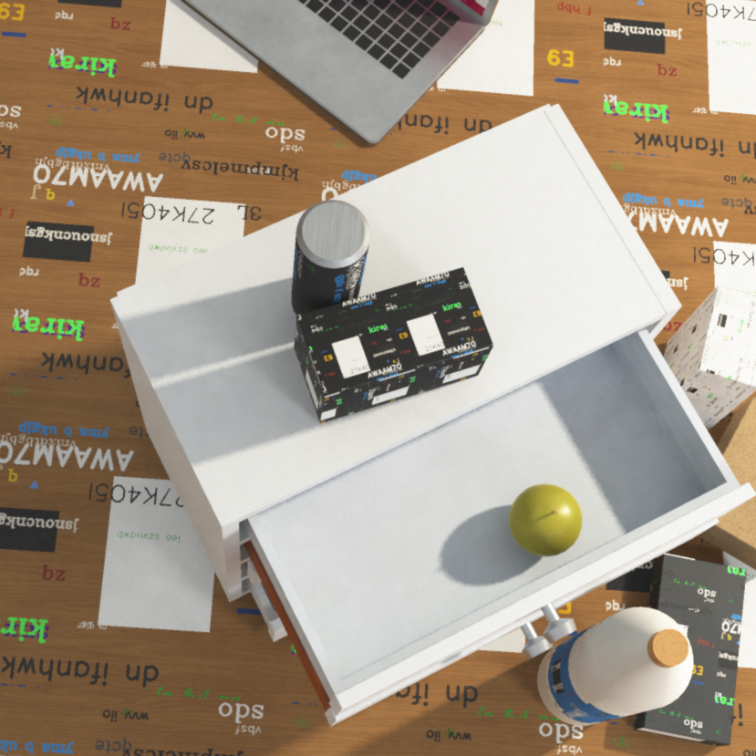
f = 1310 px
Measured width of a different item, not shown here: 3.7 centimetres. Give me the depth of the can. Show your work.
Actual size ≈ 5.0 cm
Opposite edges: (295, 255), (365, 261)
Size in pixels = √((365 − 295)² + (261 − 255)²) = 70 px
Depth = focal length × actual size ÷ size in pixels = 1310 × 5.0 ÷ 70 = 93.6 cm
